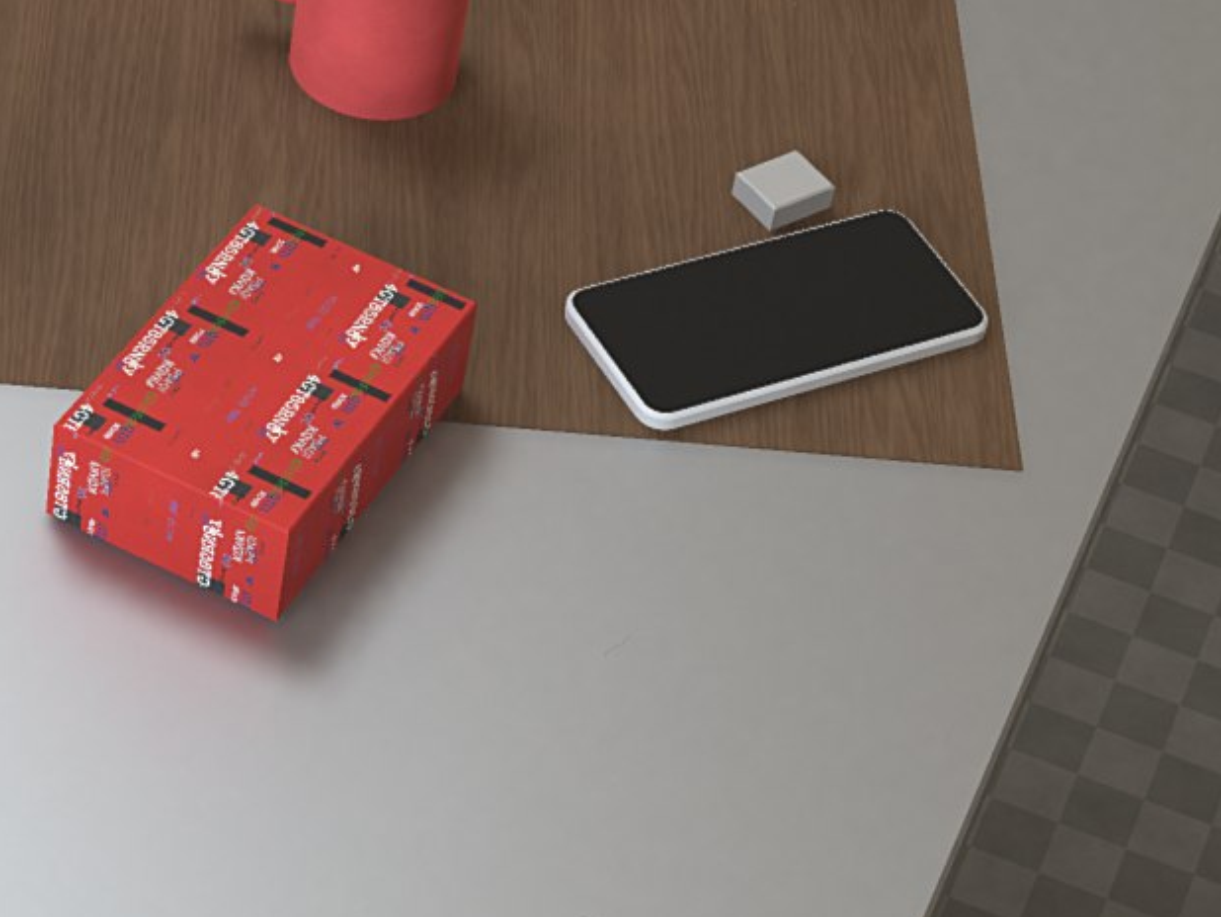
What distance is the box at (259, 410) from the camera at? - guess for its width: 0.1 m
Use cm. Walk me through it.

Physical span ≈ 10.1 cm
Edges: (150, 318), (374, 497)
Span in the image = √((374 − 150)² + (497 − 318)²) = 287 px
Focal length ≈ 4270 px
Depth = focal length × physical span ÷ span in the image = 4270 × 10.1 ÷ 287 = 150.3 cm
